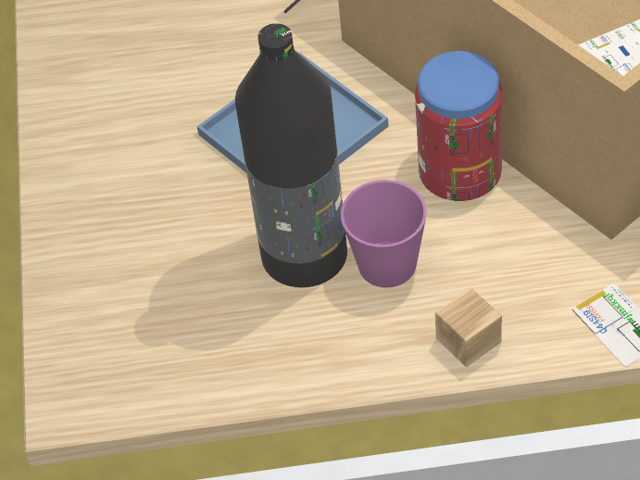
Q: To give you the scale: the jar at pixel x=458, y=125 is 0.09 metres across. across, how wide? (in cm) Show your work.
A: Physical span ≈ 9.0 cm (from the question)
So the width is 9.0 cm.
